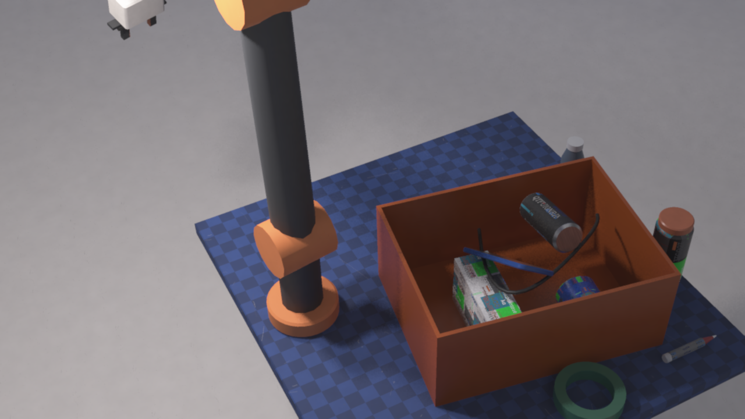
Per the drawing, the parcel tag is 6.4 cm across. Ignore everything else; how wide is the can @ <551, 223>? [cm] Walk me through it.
Distance ~ 161.6 cm
Opposite edges: (540, 233), (562, 211)
Span in pixels = sqrt((562 - 540)**2 + (233 - 211)**2) = 31 px
Focal length ~ 990 px
Actual span = distance * span in pixels / focal length = 161.6 * 31 / 990 = 5.1 cm
